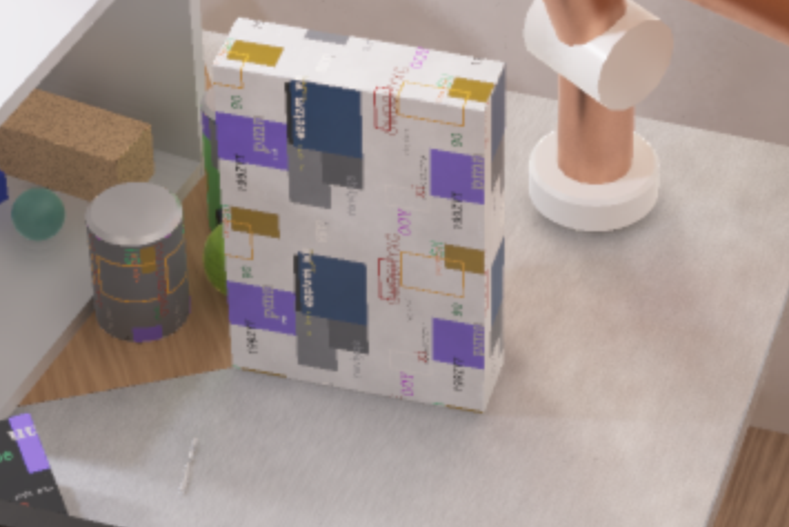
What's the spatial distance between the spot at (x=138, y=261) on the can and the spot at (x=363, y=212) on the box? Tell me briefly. They're about 0.21 meters apart.
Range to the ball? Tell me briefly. The depth is 2.49 meters.
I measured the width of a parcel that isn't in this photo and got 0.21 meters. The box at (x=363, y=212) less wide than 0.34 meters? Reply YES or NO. YES
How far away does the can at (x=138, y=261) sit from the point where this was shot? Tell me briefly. About 2.4 meters.
